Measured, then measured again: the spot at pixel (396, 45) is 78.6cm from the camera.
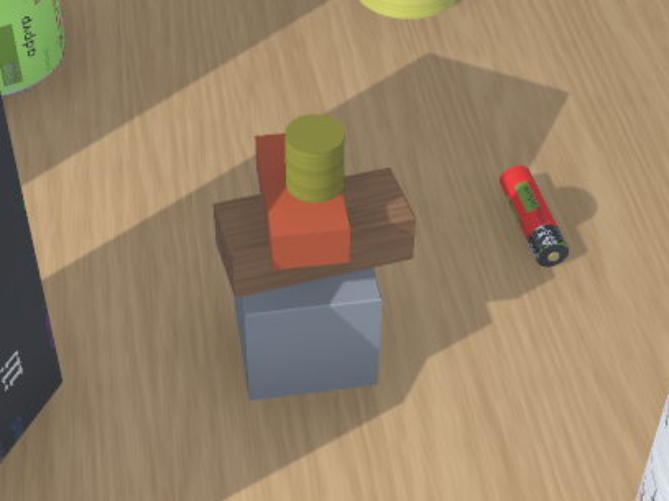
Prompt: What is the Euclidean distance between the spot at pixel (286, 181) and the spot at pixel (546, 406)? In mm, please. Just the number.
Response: 162

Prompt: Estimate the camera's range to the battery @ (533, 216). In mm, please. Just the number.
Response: 664

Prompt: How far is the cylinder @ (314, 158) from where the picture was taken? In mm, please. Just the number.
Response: 523

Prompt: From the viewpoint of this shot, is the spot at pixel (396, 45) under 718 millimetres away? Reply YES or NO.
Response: NO

